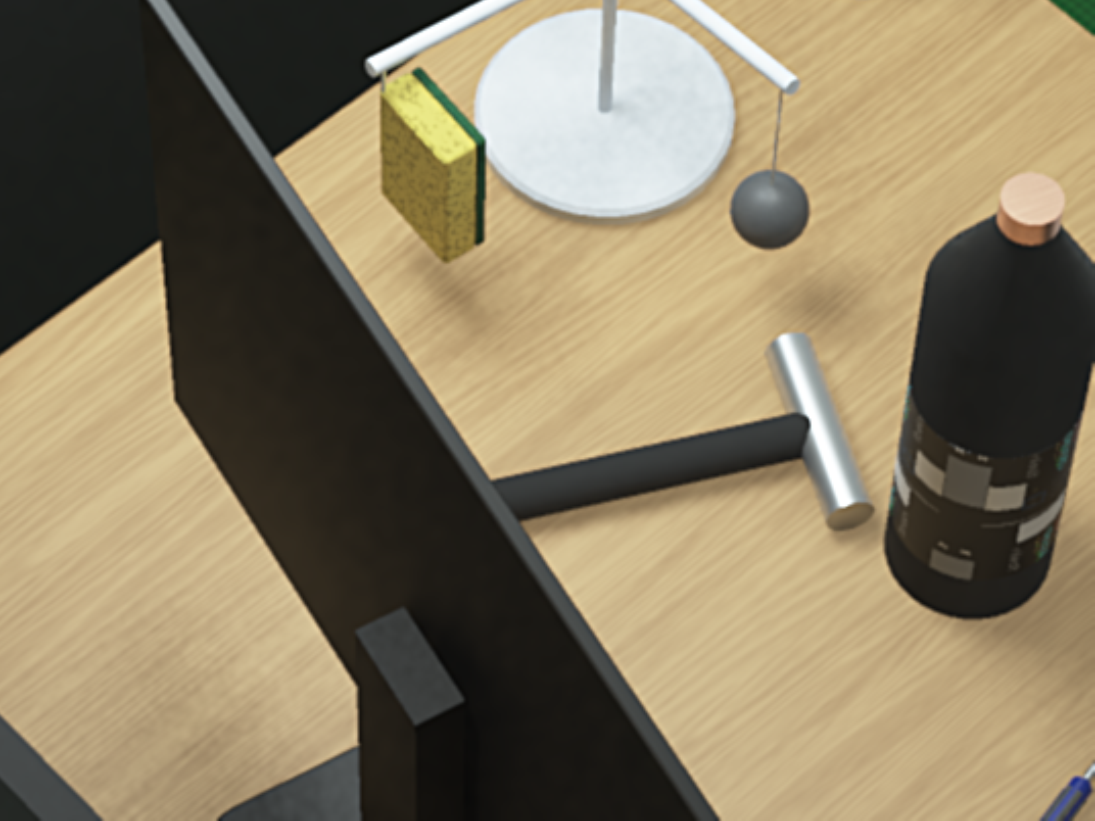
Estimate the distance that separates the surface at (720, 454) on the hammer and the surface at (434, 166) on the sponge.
Looks like 0.21 metres.

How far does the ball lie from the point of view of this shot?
It's roughly 2.37 metres from the lens.

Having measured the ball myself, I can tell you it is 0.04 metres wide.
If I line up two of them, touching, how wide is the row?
It works out to 0.08 metres.

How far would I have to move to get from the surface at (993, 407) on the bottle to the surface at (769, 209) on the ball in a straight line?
I get 0.23 metres.

